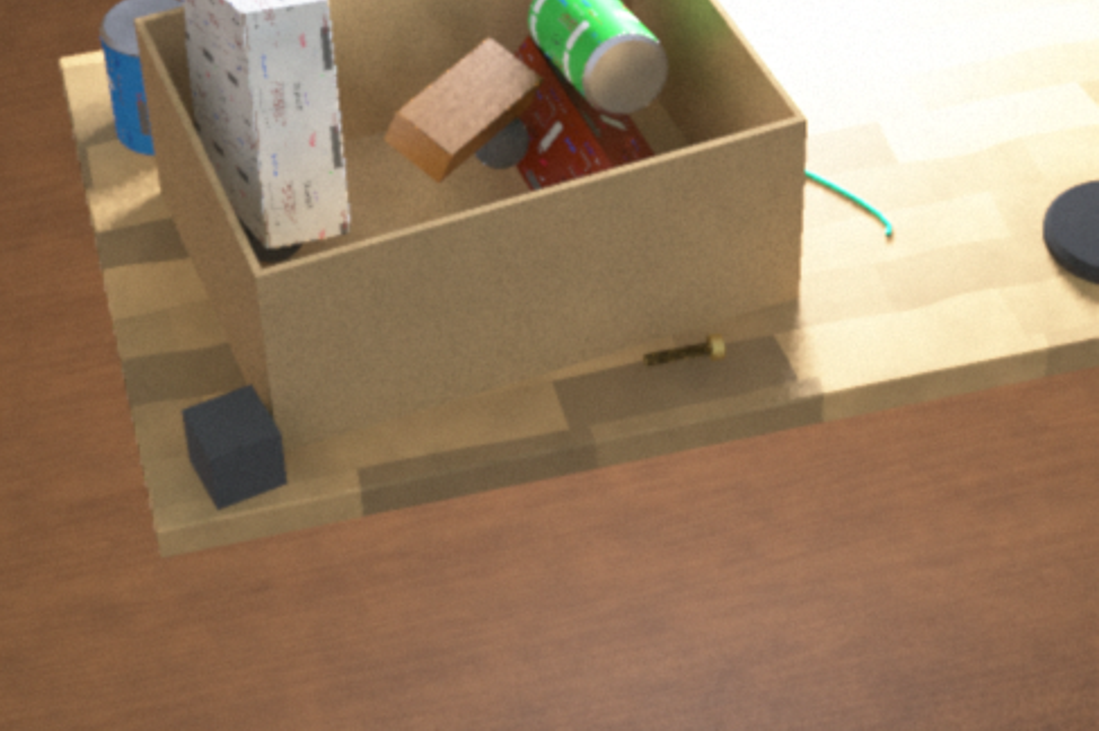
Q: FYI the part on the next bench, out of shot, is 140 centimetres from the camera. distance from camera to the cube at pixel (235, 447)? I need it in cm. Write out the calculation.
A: True size ≈ 6.4 cm
Opposite edges: (193, 462), (278, 430)
Size in pixels = sqrt((278 - 193)^2 + (462 - 430)^2) = 91 px
Focal length ≈ 2820 px
Depth = focal length * true size / size in pixels = 2820 * 6.4 / 91 = 198.3 cm
